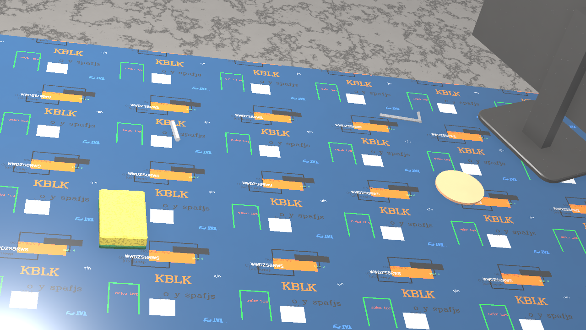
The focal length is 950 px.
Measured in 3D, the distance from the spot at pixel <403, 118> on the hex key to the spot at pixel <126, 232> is 63 centimeters.
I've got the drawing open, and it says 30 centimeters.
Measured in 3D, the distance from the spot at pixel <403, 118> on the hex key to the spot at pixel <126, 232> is 30 centimeters.
